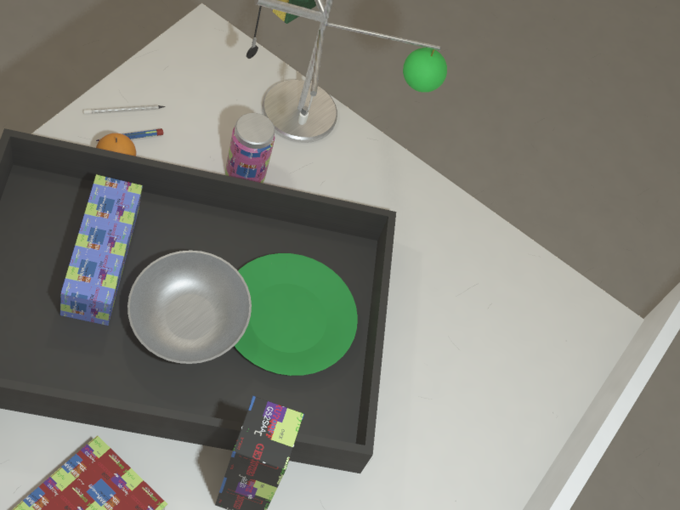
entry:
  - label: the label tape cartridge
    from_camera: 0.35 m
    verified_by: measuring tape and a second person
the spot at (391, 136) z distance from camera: 2.67 m
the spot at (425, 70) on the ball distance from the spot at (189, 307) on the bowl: 0.49 m
